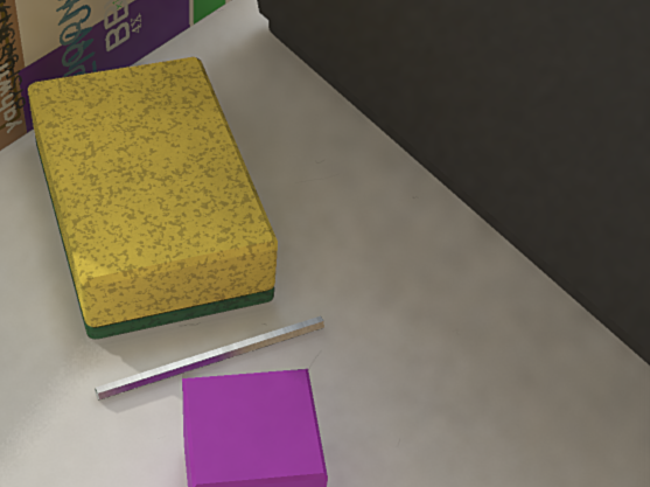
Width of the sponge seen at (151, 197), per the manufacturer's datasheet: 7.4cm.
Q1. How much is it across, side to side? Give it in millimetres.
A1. 74 mm

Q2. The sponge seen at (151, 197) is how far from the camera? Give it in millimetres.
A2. 438 mm

